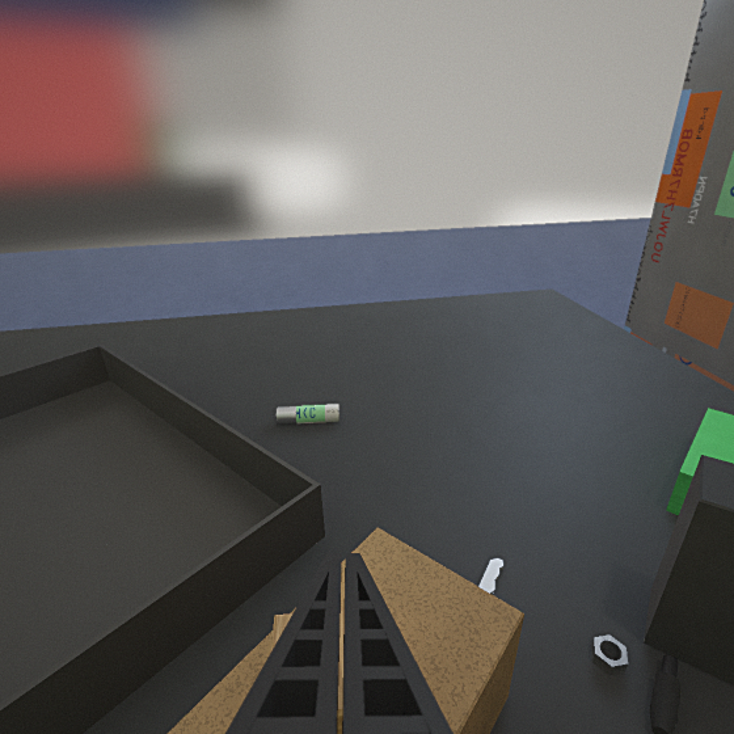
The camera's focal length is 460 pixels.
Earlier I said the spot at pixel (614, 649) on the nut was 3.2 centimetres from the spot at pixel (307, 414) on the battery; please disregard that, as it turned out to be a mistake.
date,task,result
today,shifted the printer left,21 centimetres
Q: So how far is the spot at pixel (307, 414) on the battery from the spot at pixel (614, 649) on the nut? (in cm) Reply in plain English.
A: As the crow flies, the spot at pixel (307, 414) on the battery to the spot at pixel (614, 649) on the nut is 24.3 centimetres.
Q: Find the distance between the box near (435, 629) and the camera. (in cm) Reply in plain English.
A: The depth at the box near (435, 629) is 16.2 centimetres.
